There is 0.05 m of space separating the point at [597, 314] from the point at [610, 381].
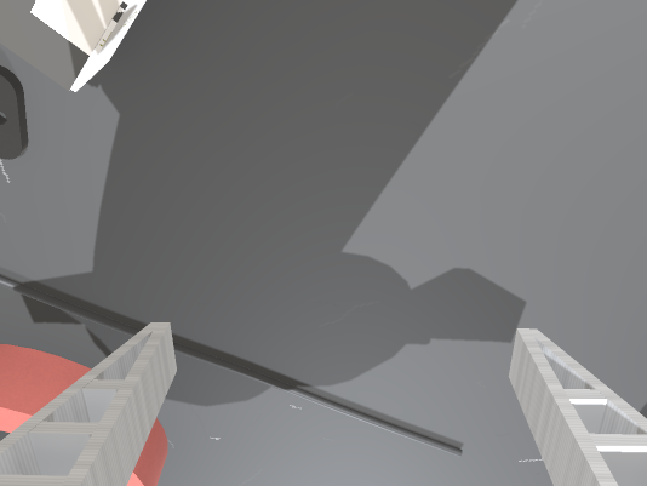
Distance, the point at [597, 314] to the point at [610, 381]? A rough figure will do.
0.05 m.
